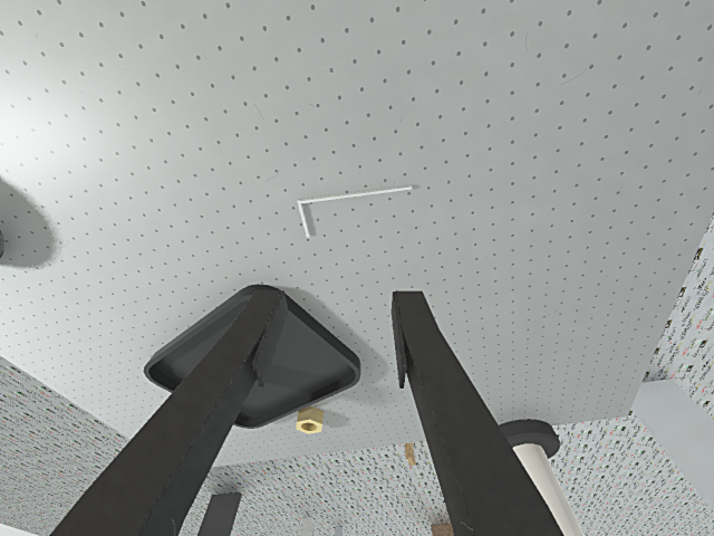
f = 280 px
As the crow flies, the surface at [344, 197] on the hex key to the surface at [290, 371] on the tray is 21 cm.
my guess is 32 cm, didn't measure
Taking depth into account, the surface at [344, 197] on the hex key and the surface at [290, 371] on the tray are 21 cm apart.
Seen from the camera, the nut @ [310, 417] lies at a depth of 34 cm.
